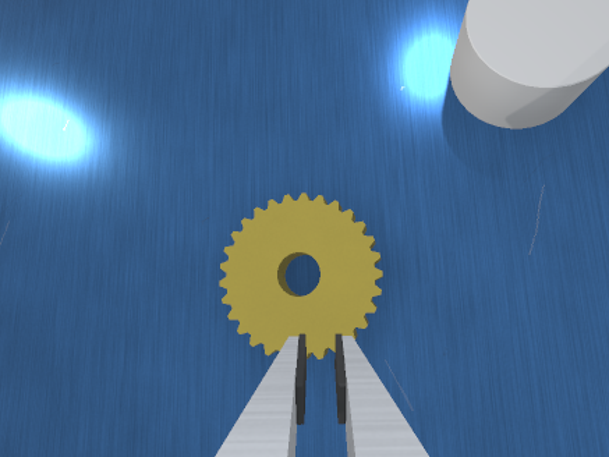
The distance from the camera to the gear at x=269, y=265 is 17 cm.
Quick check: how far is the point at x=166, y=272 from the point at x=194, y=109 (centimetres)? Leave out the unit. 8.2
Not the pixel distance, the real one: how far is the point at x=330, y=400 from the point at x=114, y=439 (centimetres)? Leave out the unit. 9.8
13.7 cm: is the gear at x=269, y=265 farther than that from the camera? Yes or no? yes
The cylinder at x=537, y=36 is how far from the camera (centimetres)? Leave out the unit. 13.9
